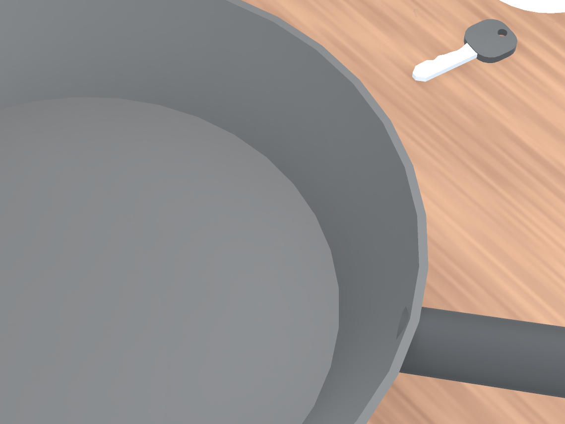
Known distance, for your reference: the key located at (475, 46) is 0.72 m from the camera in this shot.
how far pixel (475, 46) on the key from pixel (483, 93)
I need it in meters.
0.026 m.
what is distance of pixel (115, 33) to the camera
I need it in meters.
0.684 m.
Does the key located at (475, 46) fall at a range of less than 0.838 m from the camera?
Yes.
